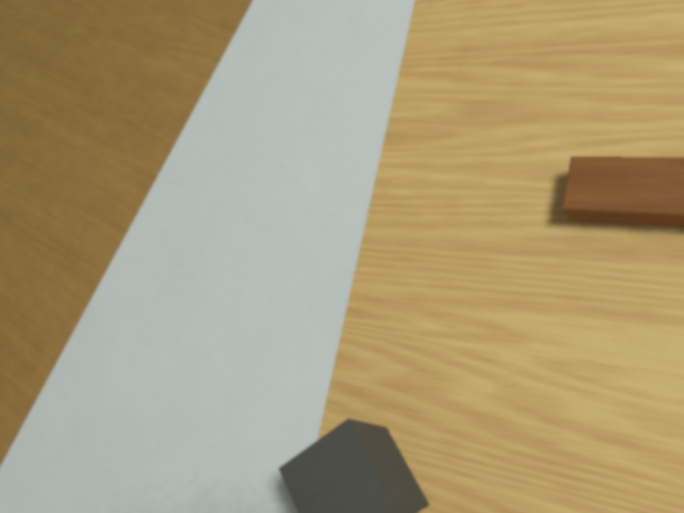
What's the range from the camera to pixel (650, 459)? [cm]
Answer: 31.4cm
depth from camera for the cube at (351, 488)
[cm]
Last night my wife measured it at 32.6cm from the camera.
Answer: 32.6cm
